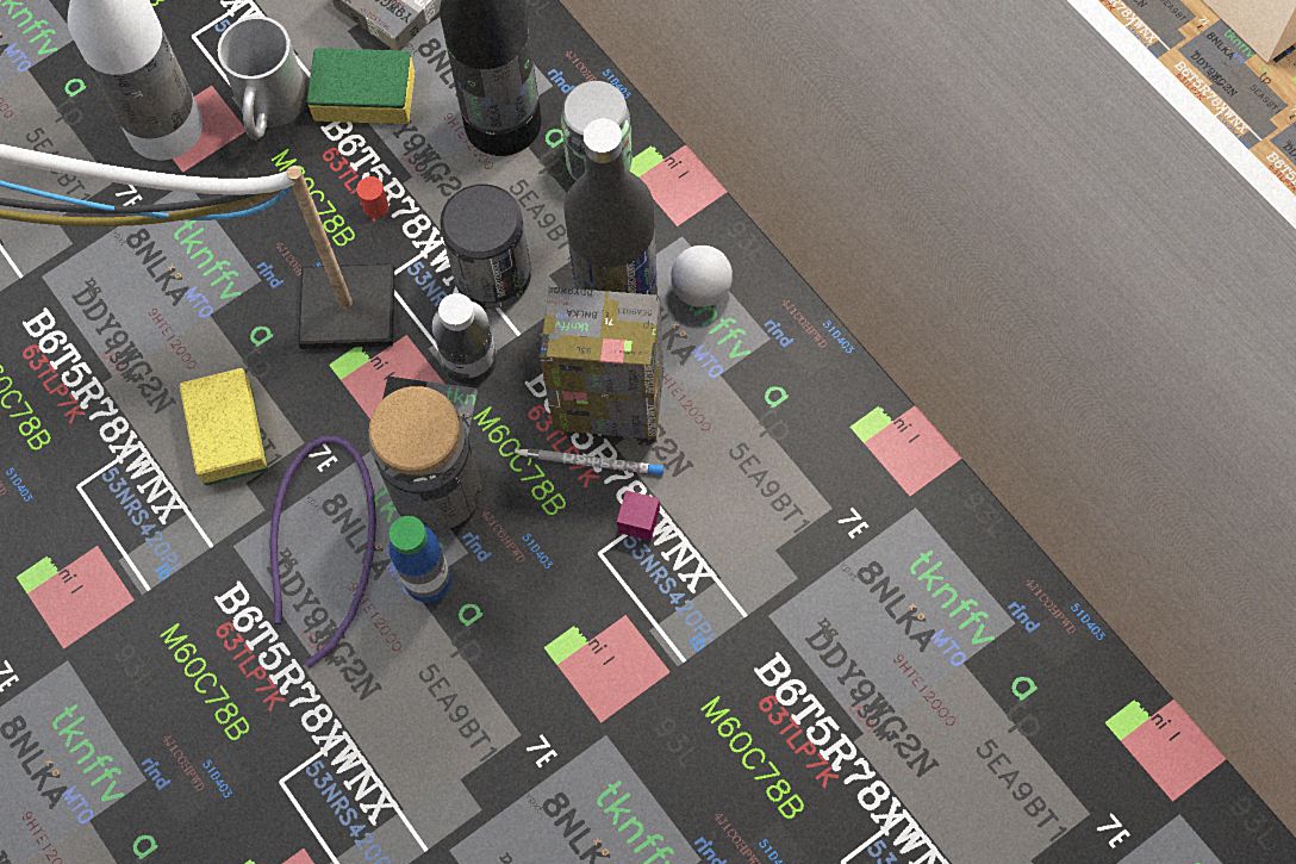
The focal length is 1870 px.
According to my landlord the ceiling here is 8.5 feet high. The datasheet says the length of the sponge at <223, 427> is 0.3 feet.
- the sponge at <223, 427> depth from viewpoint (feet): 5.2
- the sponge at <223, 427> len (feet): 0.3
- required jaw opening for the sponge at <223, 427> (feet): 0.2
